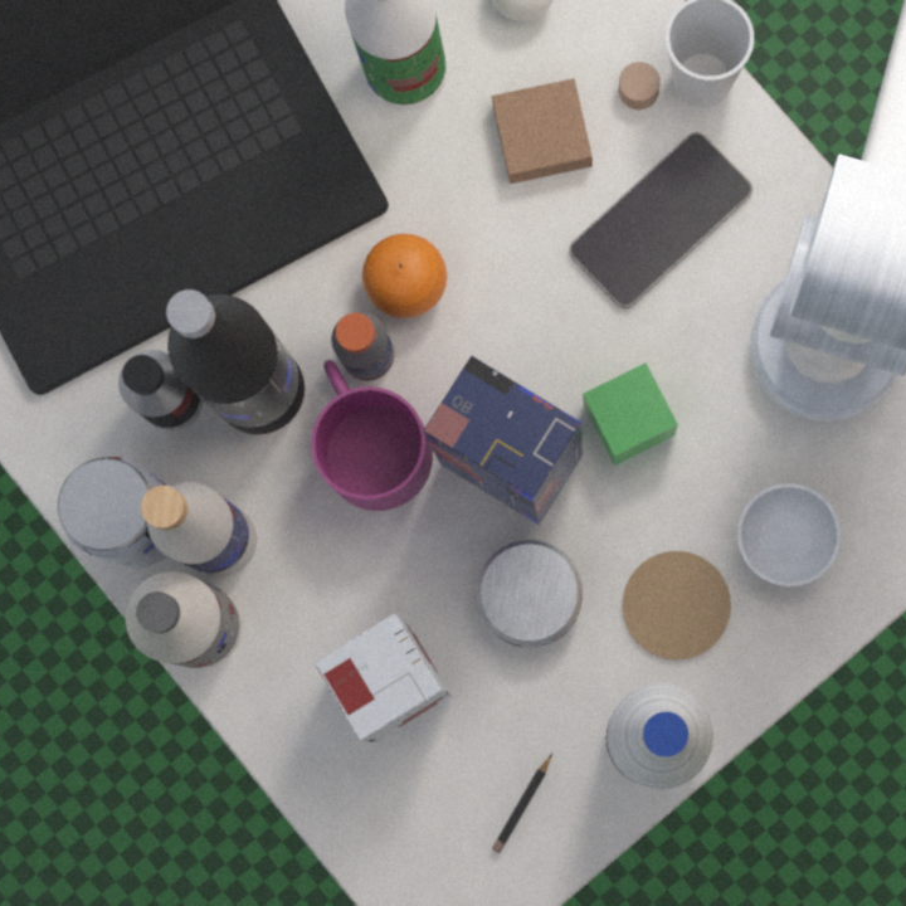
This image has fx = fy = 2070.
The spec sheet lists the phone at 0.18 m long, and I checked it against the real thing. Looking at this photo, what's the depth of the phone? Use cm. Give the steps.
Physical size ≈ 18.0 cm (as stated)
Opposite edges: (594, 281), (726, 159)
Size in pixels = sqrt((726 - 594)^2 + (281 - 159)^2) = 180 px
Distance from the camera = focal length * physical size / size in pixels = 2070 * 18.0 / 180 = 207.0 cm
